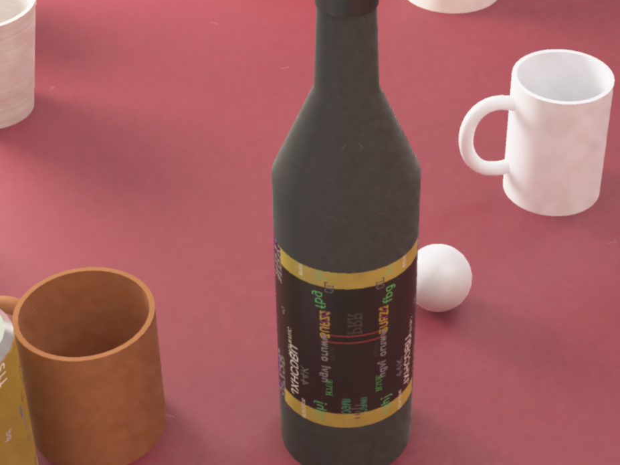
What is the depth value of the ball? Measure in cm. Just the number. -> 88.7
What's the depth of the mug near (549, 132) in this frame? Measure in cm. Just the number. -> 95.8
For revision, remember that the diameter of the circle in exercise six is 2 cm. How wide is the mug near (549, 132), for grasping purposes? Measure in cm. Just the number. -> 9.9
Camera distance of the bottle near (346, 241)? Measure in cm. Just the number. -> 70
